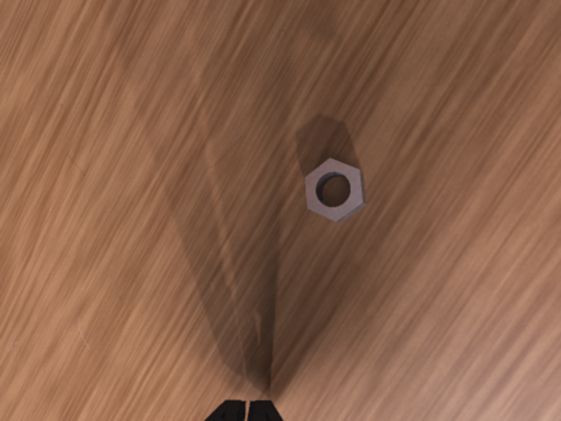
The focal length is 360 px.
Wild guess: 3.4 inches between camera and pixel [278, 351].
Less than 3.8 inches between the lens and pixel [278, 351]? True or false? False.
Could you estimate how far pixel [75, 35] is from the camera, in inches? 6.2 inches.
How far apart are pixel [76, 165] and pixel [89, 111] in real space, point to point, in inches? 0.9 inches.
